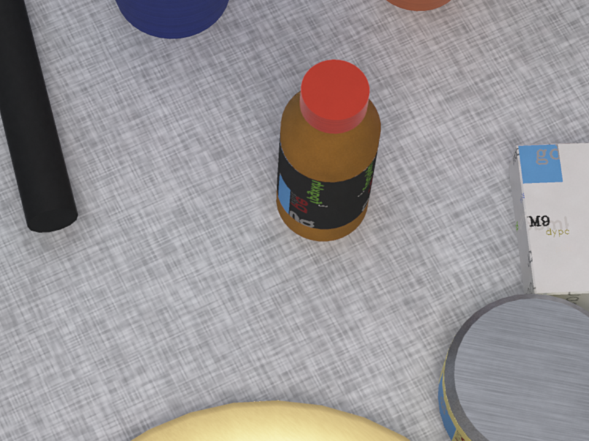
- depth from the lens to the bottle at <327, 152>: 792 millimetres
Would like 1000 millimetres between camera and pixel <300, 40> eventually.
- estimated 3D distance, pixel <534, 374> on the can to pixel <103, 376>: 200 millimetres
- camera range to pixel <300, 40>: 918 millimetres
